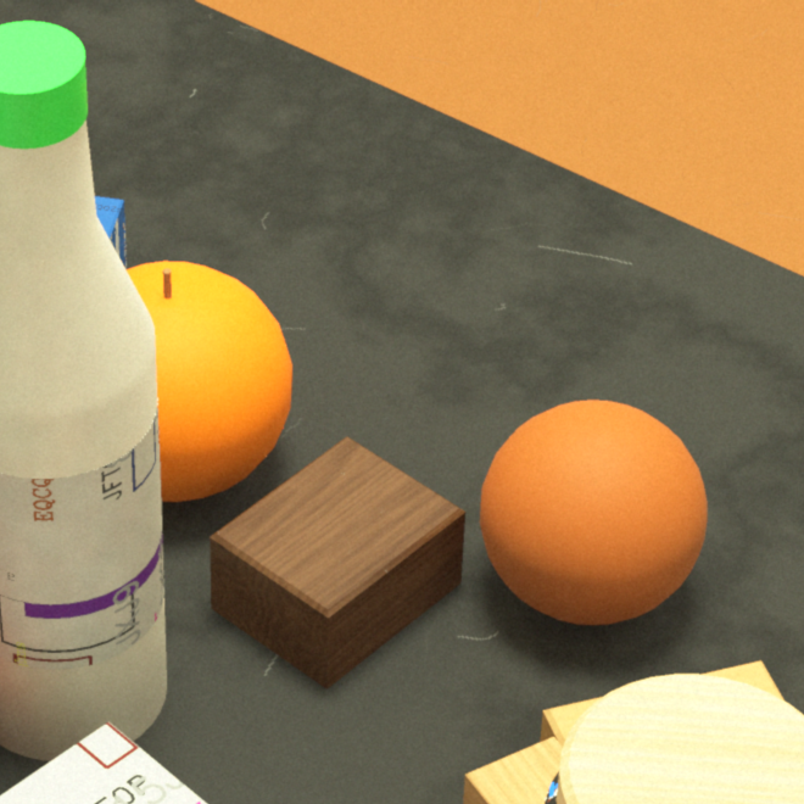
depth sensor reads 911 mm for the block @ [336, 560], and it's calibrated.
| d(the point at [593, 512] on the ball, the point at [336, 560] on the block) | 77 mm. |
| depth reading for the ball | 888 mm. |
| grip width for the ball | 65 mm. |
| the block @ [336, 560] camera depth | 911 mm. |
